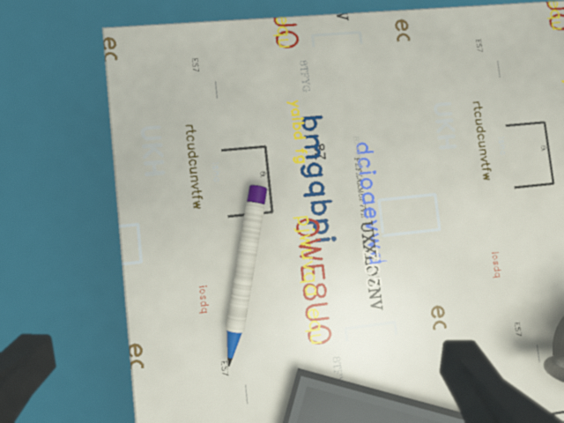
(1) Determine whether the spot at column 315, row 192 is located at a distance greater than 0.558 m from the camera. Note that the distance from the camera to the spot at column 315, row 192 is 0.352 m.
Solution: no
